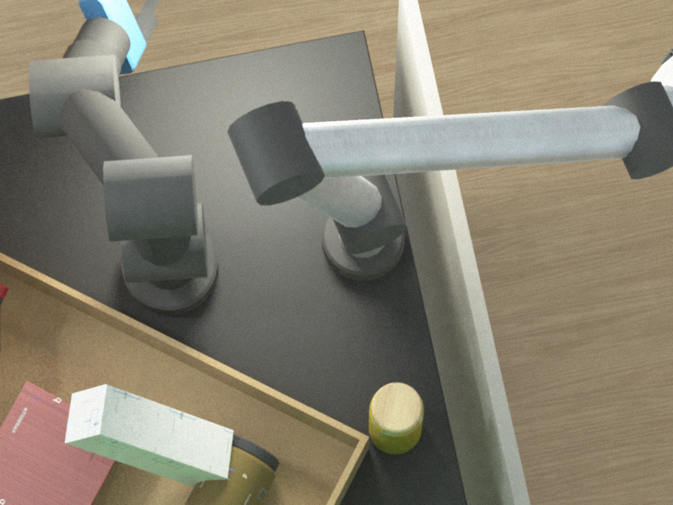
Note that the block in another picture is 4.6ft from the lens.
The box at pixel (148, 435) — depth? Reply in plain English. The depth of the box at pixel (148, 435) is 10.7ft.
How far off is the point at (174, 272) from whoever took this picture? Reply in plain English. The point at (174, 272) is at a depth of 11ft.
